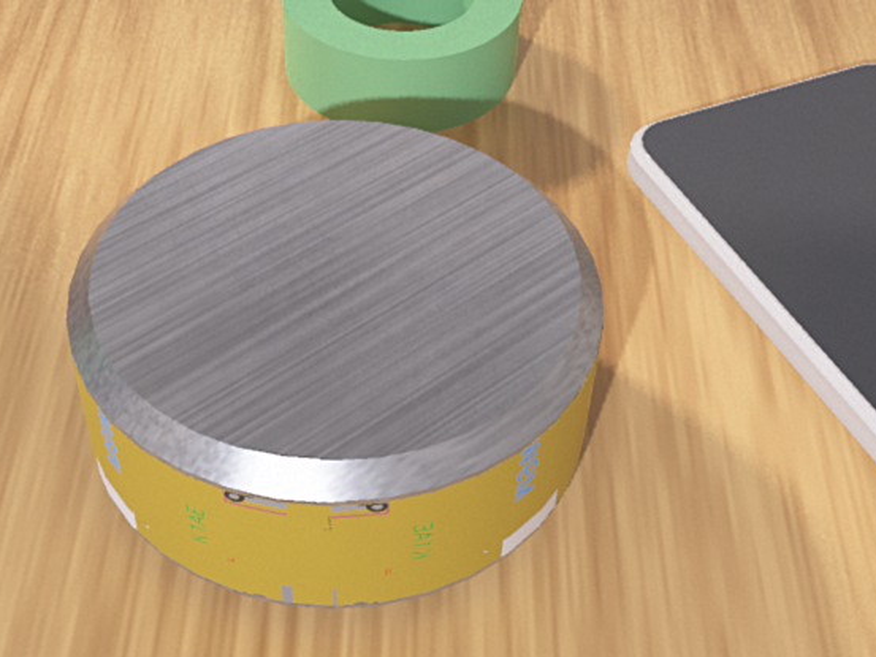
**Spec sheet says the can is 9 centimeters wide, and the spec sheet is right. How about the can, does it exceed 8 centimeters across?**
yes

